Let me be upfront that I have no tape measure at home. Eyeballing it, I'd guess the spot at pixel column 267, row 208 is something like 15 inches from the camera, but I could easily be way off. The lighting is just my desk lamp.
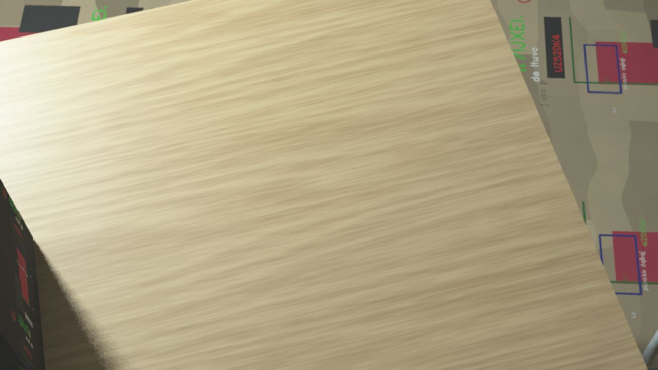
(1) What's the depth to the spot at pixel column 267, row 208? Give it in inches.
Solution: The distance between the lens and the spot at pixel column 267, row 208 is 19.9 inches.
